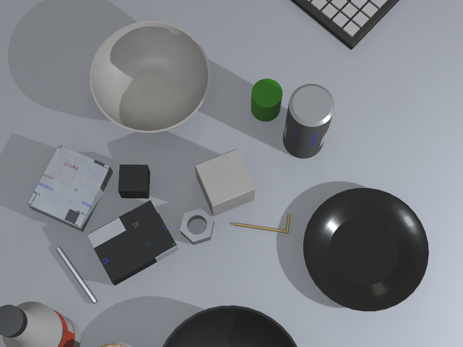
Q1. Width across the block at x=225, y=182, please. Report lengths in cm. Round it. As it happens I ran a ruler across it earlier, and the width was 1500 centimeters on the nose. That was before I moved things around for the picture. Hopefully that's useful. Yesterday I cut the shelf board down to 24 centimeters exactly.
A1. That 1500 centimeters doesn't fit this picture. I'd estimate 6 centimeters.

